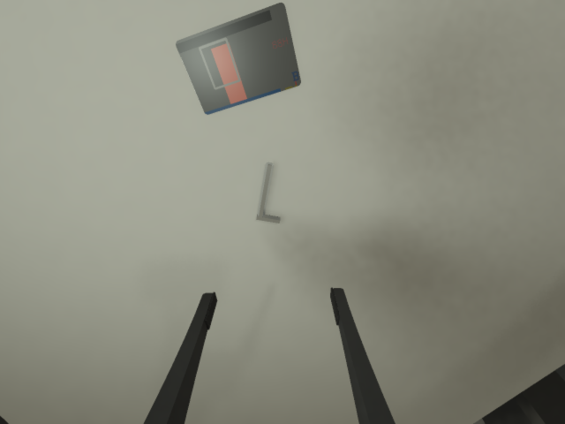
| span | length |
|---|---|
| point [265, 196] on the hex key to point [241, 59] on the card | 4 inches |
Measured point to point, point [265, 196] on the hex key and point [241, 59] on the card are 4 inches apart.
